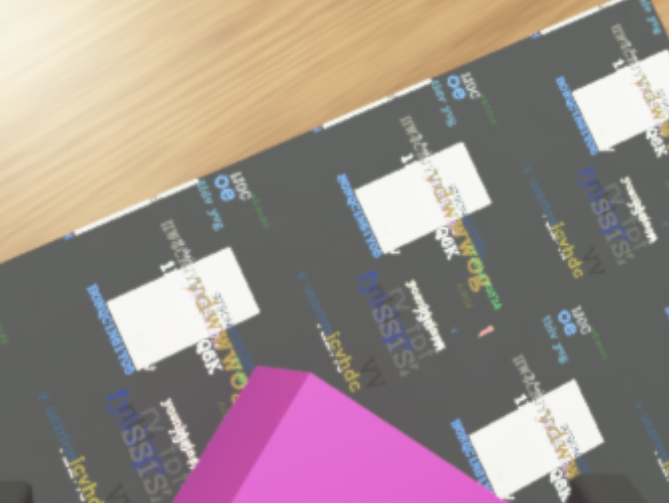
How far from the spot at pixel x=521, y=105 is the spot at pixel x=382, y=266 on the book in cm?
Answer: 5.6 centimetres
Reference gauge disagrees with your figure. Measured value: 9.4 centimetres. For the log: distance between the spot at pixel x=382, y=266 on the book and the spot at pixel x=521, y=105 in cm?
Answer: 9.4 centimetres
